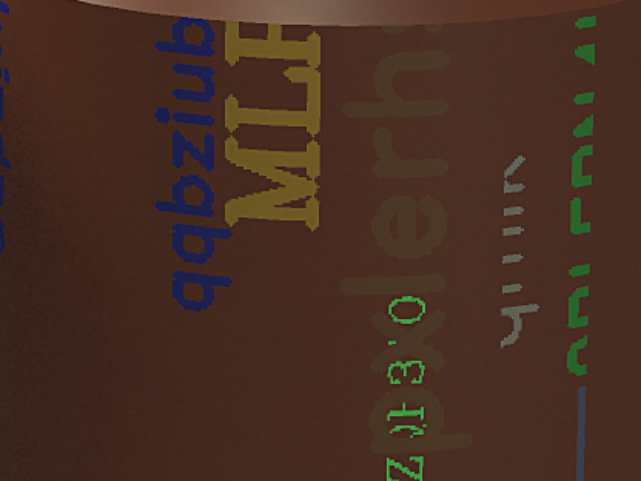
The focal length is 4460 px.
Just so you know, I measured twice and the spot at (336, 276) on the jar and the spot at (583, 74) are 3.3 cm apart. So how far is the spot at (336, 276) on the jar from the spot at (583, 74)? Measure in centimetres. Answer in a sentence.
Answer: It comes to 3.3 cm.
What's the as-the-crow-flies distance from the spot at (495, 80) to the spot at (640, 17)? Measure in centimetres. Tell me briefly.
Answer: Straight line: 2 cm.
